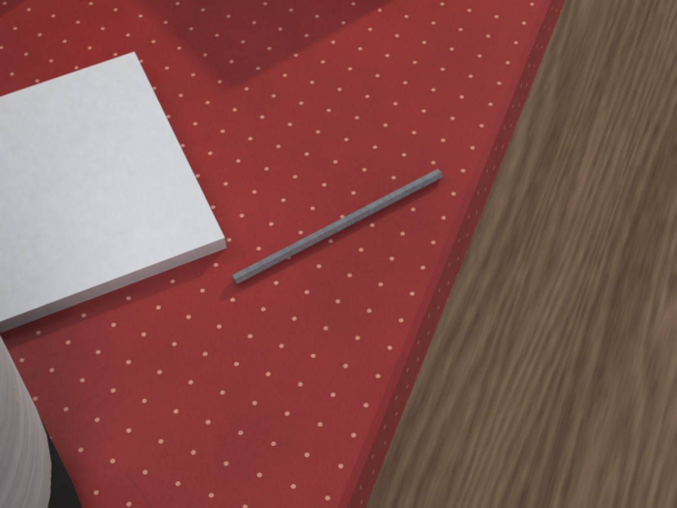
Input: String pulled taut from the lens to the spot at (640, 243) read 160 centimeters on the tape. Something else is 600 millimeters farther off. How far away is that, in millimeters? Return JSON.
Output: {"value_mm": 2200}
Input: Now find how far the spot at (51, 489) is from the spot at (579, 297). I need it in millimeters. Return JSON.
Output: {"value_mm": 1256}
